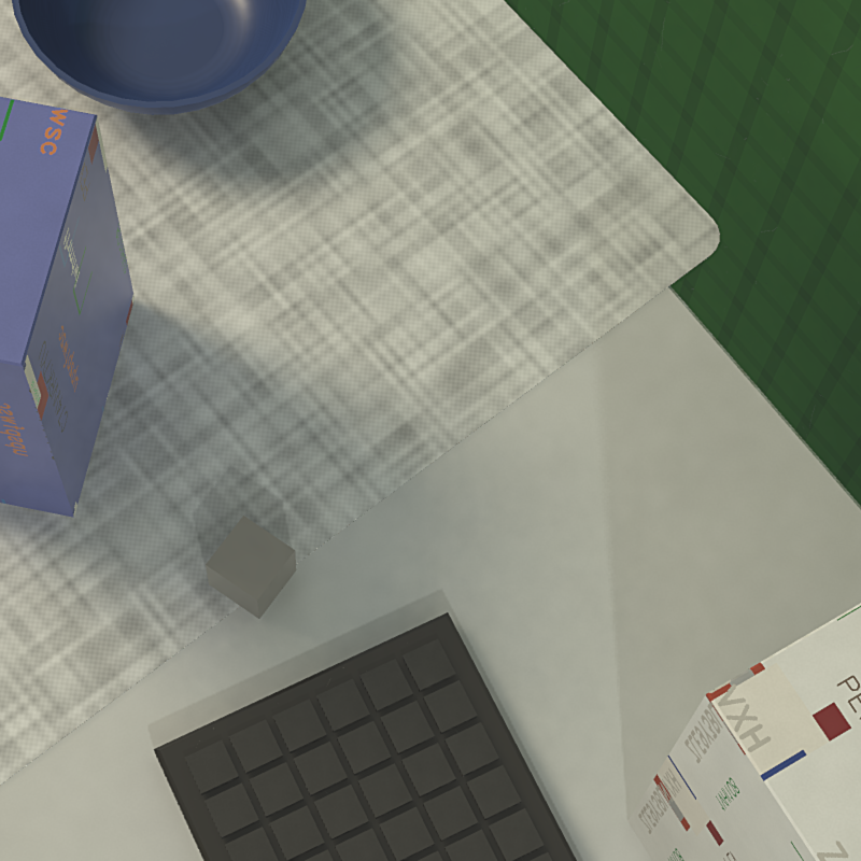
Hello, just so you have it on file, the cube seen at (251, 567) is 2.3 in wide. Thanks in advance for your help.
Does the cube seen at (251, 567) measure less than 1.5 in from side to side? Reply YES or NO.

NO

